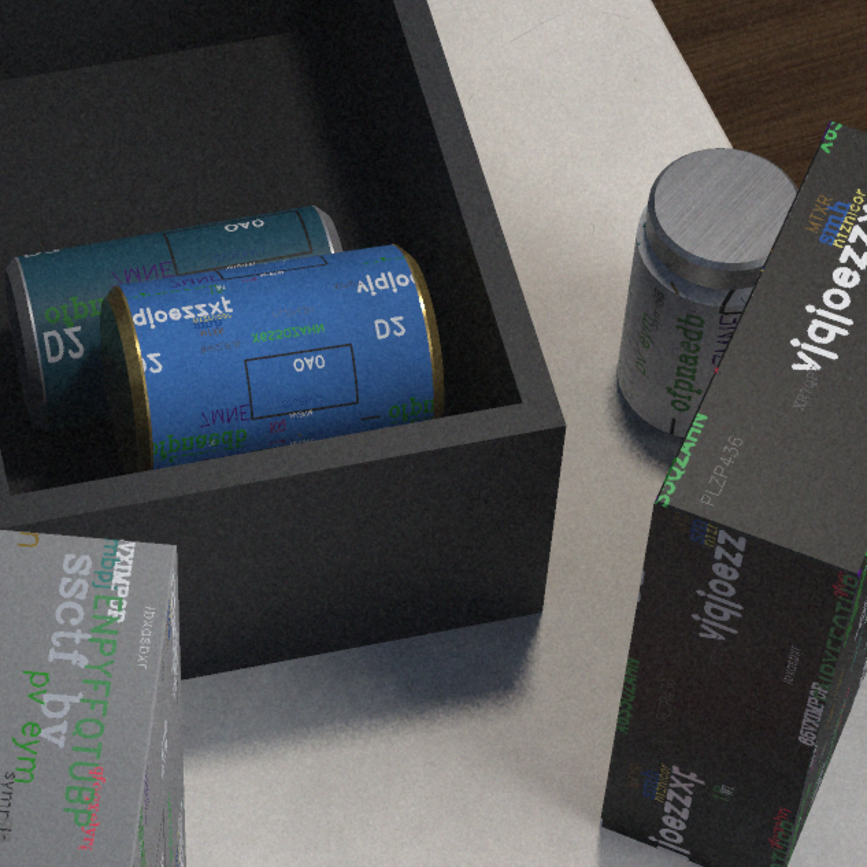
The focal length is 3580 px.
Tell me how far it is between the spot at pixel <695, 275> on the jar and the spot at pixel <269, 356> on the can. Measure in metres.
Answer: 0.16 m.
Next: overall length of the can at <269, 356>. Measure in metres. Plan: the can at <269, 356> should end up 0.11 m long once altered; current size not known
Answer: 0.12 m.
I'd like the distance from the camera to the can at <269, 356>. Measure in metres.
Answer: 1.23 m.
